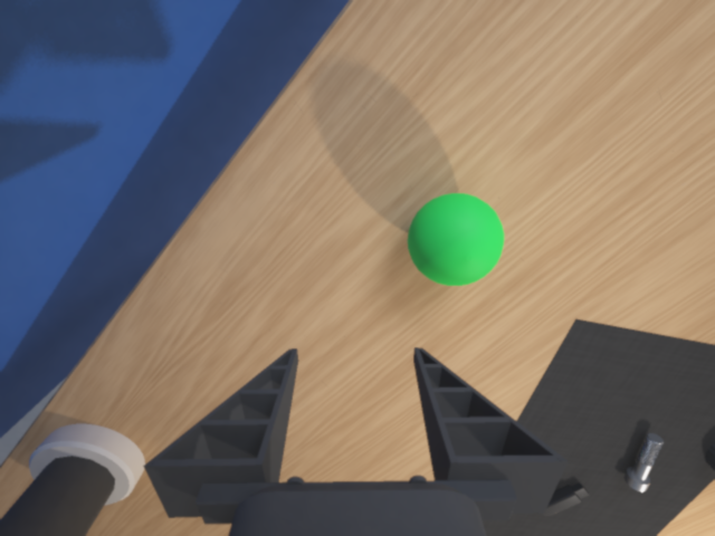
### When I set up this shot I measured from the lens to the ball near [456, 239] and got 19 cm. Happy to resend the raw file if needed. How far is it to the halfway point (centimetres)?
9.5

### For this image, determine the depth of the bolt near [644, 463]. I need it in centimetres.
34.7

